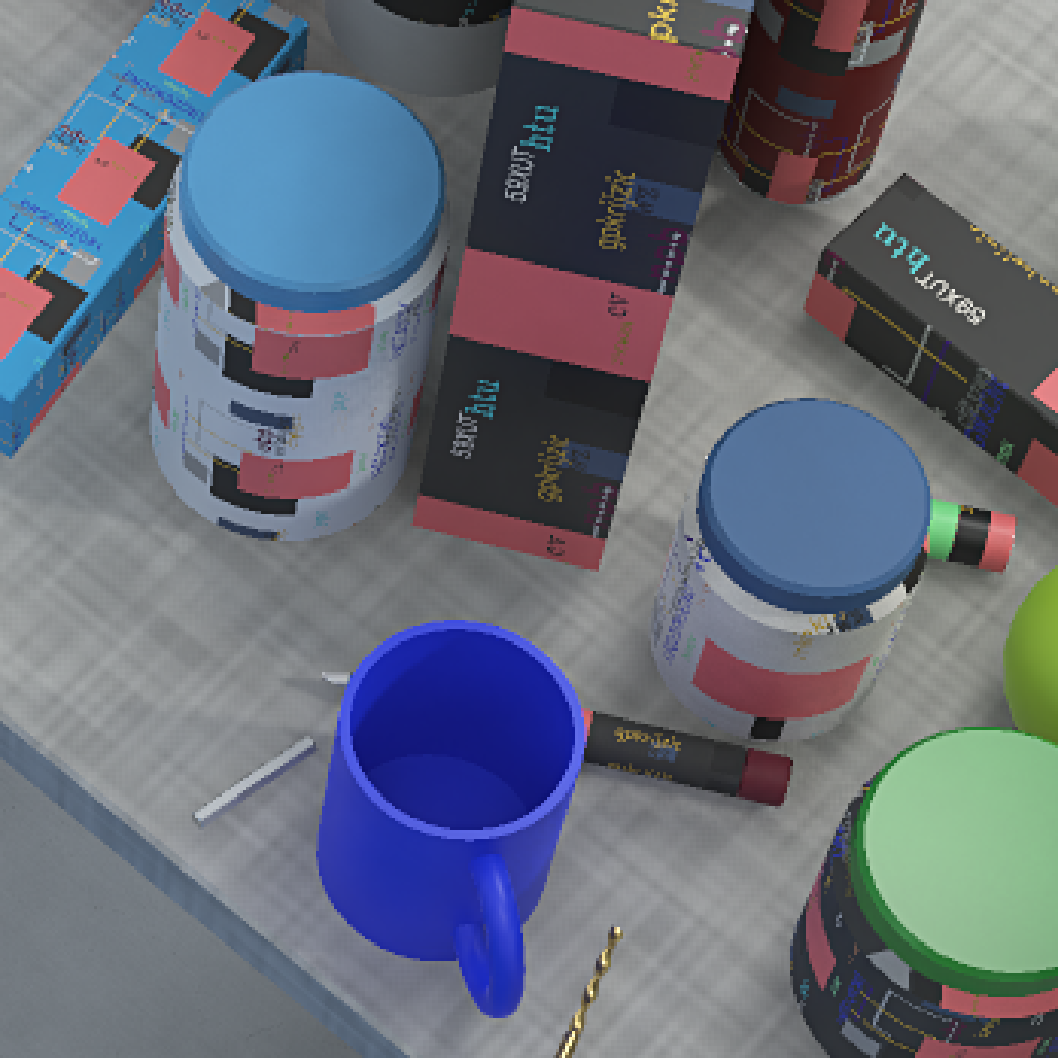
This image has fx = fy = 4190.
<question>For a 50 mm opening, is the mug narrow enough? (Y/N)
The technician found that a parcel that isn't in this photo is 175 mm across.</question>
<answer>N.</answer>
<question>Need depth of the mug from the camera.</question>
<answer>~1286 mm.</answer>
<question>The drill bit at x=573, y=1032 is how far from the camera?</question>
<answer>~1244 mm.</answer>
